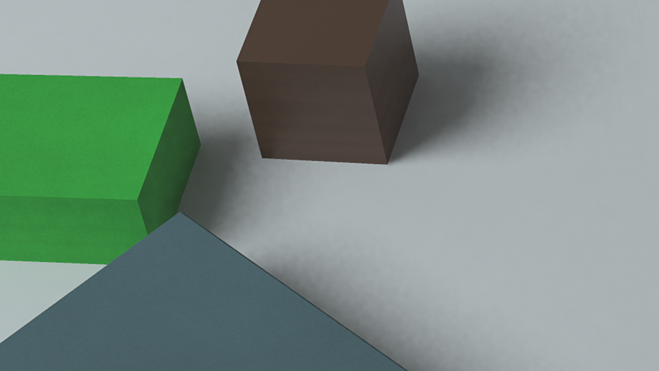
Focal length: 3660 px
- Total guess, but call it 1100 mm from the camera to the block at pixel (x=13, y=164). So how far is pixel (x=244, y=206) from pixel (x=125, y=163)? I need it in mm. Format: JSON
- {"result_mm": 34}
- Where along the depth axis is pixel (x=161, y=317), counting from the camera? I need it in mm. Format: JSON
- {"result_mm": 843}
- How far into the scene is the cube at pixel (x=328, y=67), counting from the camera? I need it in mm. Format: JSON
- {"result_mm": 883}
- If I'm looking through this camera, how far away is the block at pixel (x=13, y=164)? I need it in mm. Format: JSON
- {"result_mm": 892}
